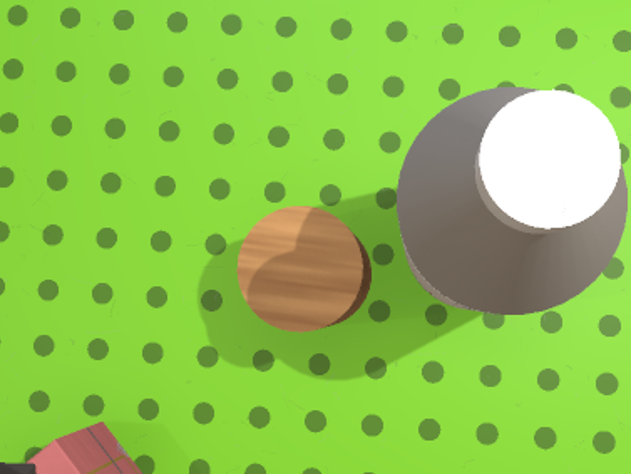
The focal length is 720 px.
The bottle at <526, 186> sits 15 centimetres from the camera.
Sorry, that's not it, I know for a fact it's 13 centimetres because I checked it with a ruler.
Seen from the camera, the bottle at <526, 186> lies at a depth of 13 centimetres.
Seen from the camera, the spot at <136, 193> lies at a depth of 33 centimetres.
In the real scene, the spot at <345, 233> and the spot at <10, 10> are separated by 20 centimetres, point to point.
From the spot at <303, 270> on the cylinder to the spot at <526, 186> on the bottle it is 14 centimetres.
